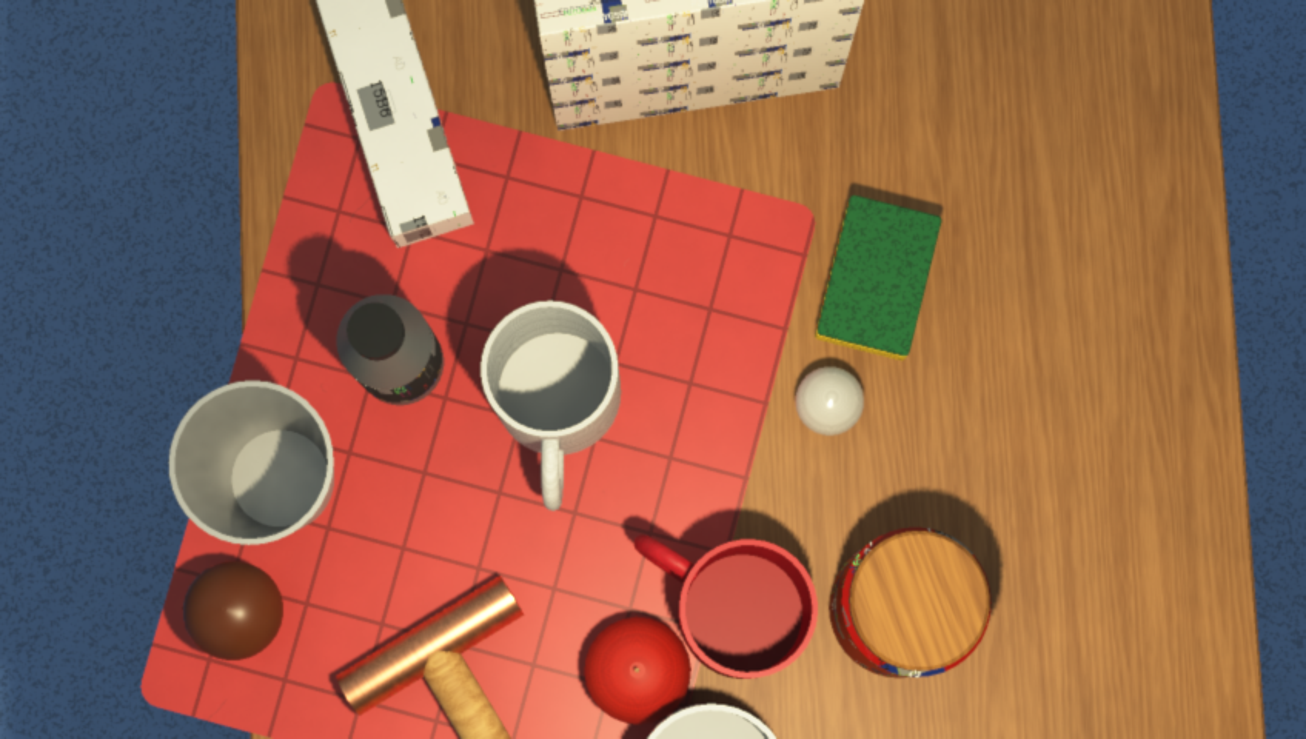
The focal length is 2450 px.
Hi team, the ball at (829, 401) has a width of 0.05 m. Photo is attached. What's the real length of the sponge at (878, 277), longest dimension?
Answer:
0.11 m.
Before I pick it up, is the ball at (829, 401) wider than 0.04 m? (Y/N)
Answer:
Y.
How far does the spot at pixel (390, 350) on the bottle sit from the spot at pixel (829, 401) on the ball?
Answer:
It comes to 0.34 m.
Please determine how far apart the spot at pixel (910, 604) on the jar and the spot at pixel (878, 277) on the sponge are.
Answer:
I get 0.29 m.
